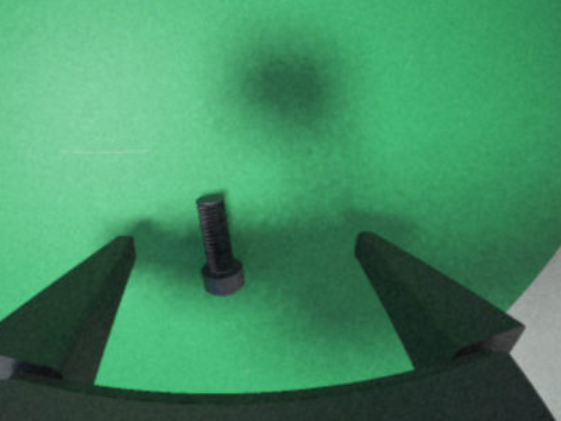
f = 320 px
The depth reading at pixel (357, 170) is 15.5 cm.
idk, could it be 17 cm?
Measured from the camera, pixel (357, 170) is 15.5 cm away.
